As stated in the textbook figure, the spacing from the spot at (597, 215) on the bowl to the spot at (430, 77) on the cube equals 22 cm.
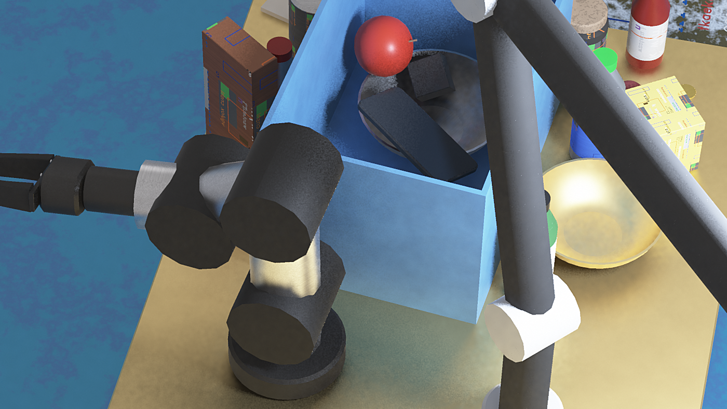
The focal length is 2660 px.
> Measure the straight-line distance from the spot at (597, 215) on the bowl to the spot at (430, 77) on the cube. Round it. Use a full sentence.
Going straight from the spot at (597, 215) on the bowl to the spot at (430, 77) on the cube covers 22 cm.
